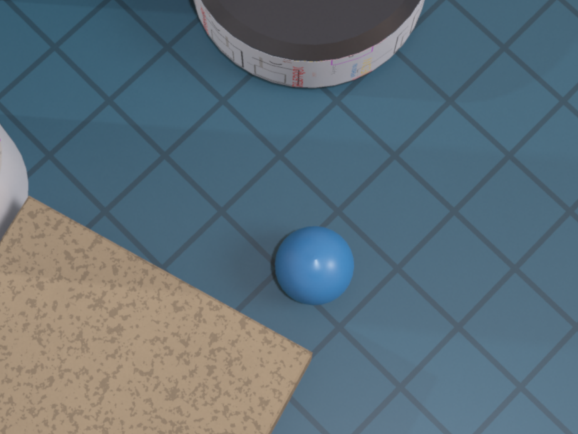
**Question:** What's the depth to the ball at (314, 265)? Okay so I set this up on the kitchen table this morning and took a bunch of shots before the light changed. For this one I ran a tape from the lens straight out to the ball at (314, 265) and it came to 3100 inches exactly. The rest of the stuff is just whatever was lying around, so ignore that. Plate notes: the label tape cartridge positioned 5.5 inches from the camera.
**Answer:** I think there's been a mix-up: it looks like 14.9 inches, not 3100 inches.

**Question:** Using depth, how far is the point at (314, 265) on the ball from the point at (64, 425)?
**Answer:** 3.7 inches

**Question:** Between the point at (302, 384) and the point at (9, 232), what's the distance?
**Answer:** 4.3 inches

